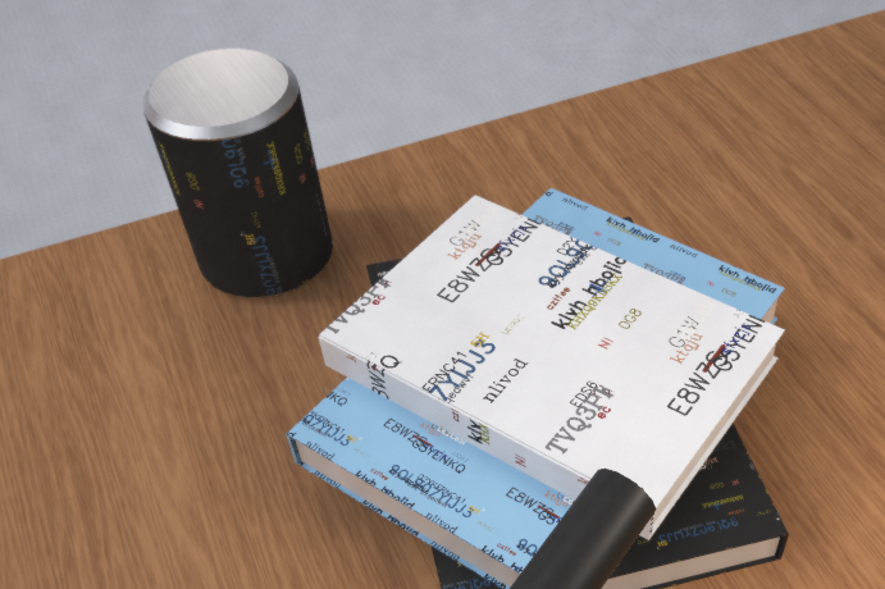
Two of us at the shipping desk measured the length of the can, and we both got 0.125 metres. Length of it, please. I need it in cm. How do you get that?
Physical size ≈ 12.5 cm (your figure)
Answer: 12.5 cm
